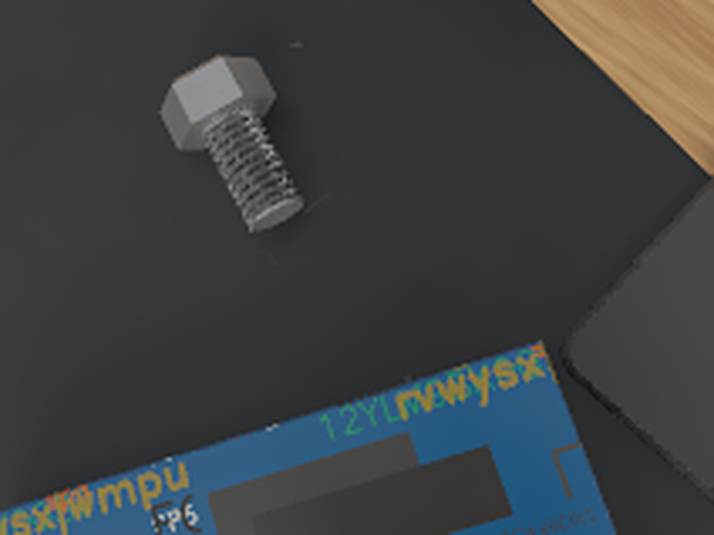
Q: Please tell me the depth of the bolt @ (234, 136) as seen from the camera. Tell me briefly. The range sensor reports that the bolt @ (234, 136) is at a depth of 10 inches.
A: 10 inches, going by the figure you gave.
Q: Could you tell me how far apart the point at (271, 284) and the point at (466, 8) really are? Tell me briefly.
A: I get 3.5 inches.
